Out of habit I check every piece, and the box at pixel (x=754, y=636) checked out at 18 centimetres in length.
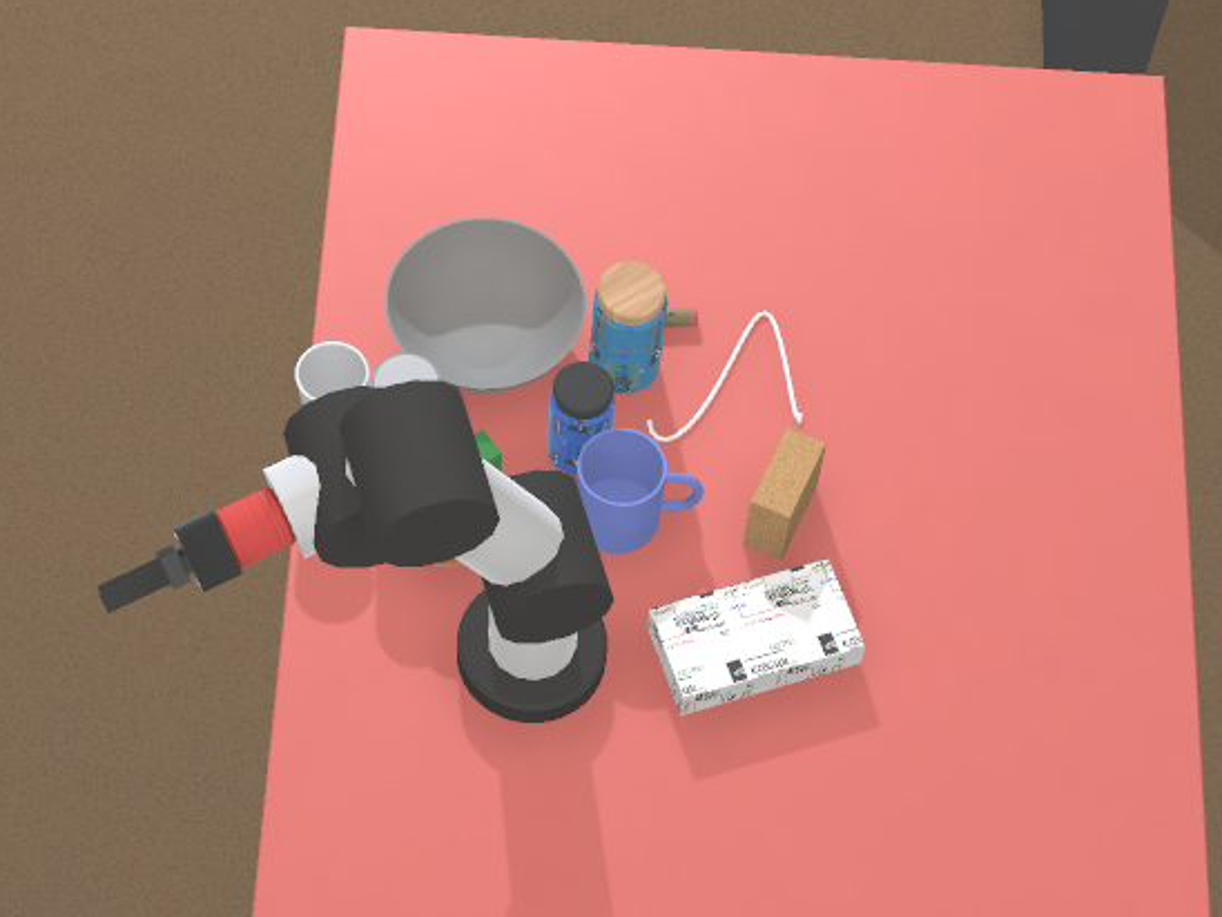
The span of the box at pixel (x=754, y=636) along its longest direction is 18 centimetres.
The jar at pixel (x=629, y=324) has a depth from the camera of 294 centimetres.
